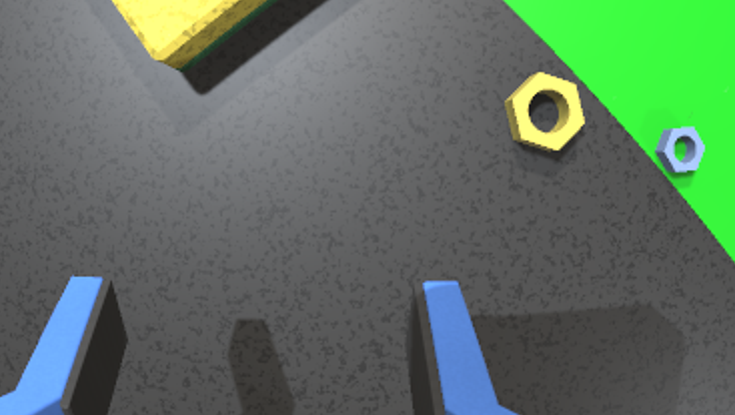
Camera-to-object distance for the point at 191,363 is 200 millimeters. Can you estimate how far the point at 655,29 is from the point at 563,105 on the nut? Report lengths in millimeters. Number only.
46
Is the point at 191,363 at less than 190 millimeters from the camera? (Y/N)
N
